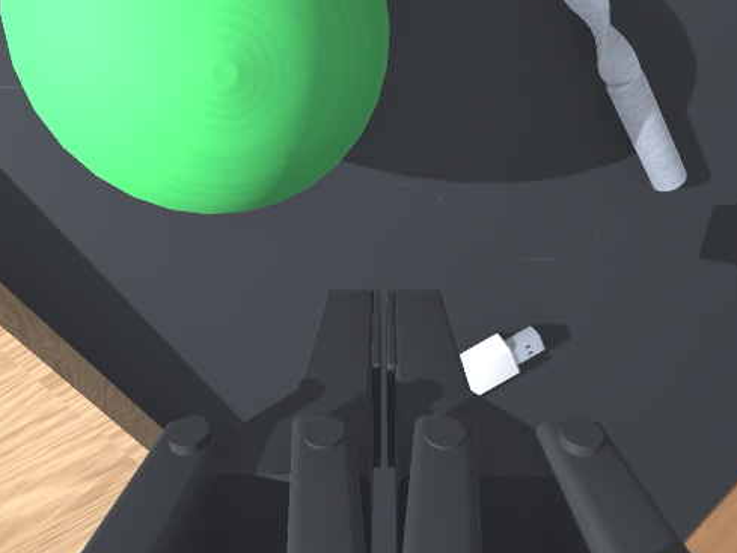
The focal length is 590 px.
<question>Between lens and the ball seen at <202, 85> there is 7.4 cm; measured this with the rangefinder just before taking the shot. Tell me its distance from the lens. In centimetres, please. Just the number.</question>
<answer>7.4</answer>
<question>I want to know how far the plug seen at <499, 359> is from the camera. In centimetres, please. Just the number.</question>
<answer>18.7</answer>
